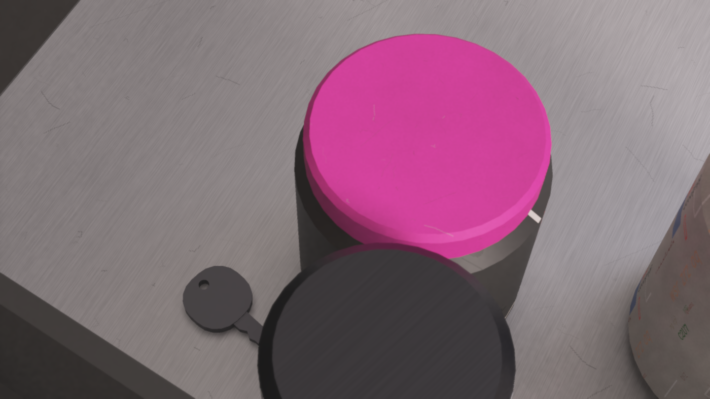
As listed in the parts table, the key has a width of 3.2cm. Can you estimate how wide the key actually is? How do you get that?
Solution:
Actual span: about 3.2 cm (given)
Answer: 3.2 cm
